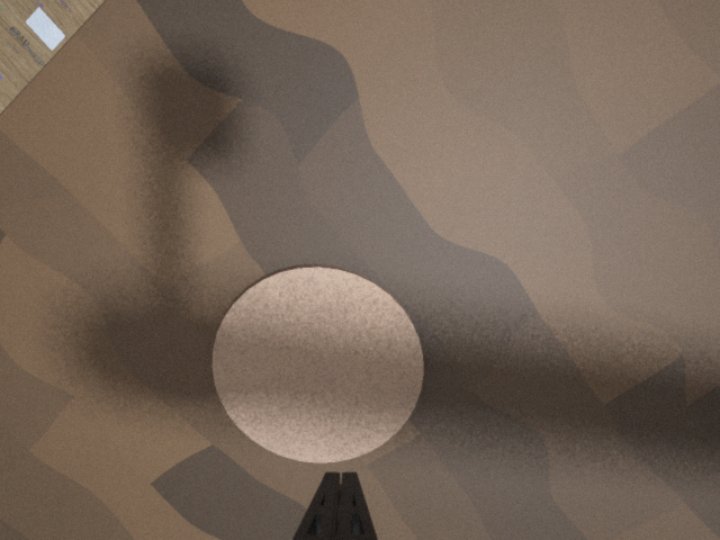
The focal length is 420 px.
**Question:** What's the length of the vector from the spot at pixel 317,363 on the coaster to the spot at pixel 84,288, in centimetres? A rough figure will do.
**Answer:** 11 centimeters

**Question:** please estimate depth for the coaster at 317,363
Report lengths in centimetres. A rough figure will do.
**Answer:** 19 centimeters

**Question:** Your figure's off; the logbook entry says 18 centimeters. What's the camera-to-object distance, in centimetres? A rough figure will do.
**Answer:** 18 centimeters

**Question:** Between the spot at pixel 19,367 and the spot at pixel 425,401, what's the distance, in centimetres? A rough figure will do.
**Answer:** 18 centimeters

